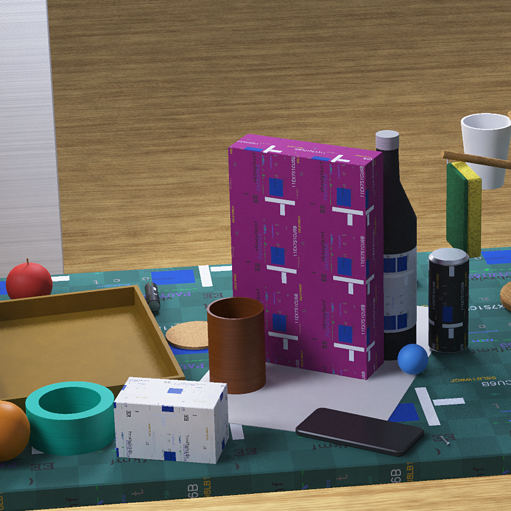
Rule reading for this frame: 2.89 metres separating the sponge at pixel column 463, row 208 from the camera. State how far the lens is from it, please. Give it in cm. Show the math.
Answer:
Depth: about 289.0 cm (given)
No estimate is needed, so the answer is 289.0 cm.
